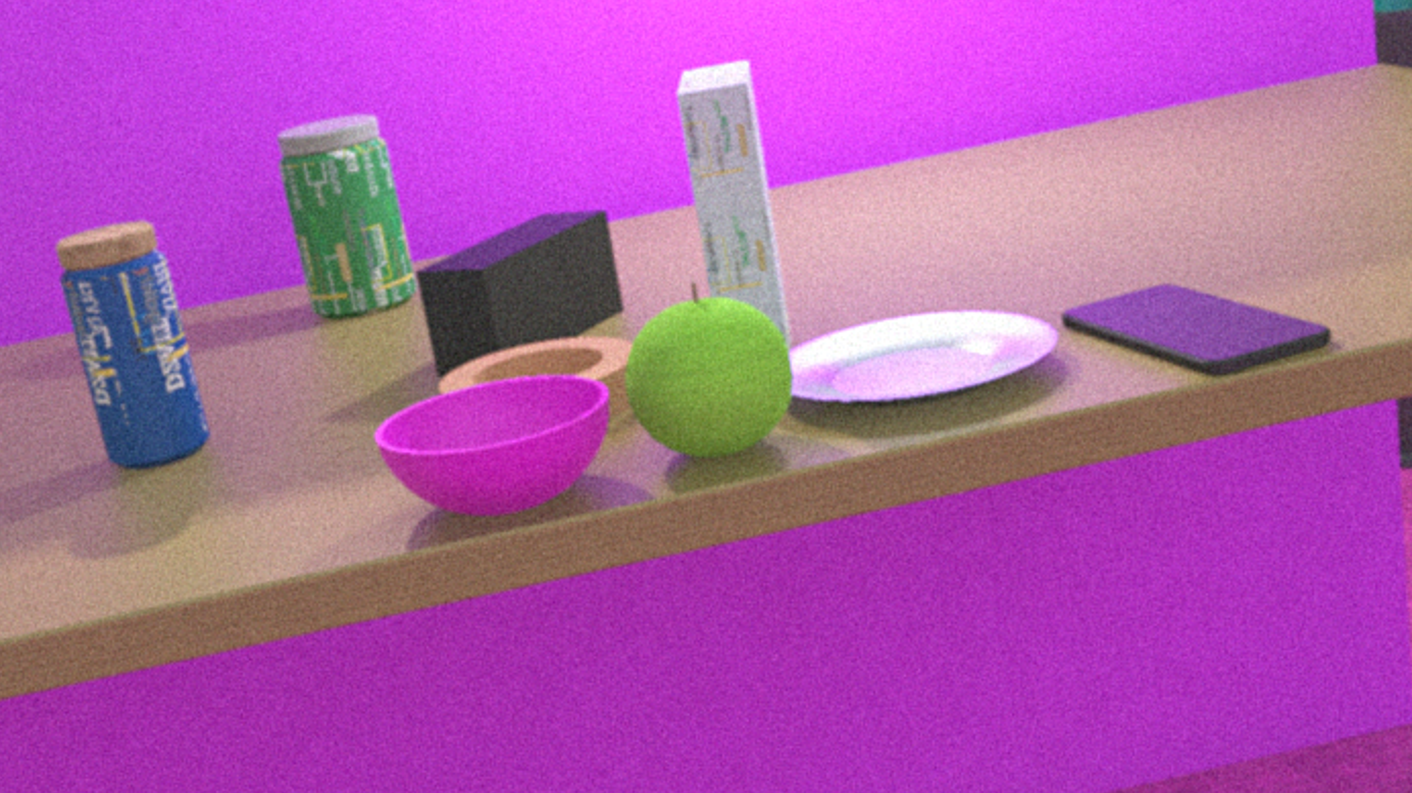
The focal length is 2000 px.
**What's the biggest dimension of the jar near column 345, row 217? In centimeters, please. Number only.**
14.3

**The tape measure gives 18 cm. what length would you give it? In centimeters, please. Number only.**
18

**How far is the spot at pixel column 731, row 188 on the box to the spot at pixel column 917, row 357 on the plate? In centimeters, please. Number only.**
17.2

